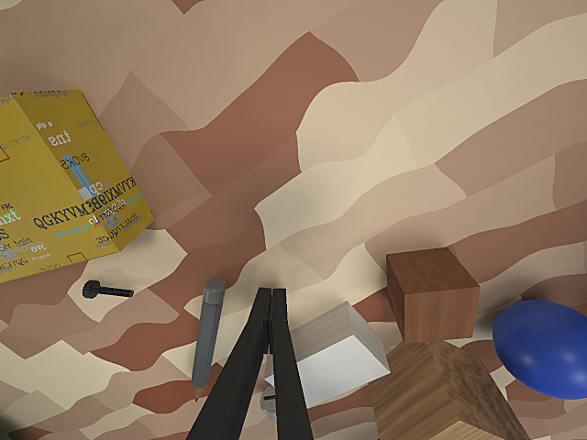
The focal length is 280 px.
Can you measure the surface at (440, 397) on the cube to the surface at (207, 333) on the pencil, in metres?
approximately 0.12 m
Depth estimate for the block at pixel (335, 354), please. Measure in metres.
approximately 0.14 m
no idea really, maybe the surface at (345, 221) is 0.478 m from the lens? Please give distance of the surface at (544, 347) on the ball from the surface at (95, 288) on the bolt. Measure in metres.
approximately 0.215 m
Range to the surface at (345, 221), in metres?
approximately 0.131 m
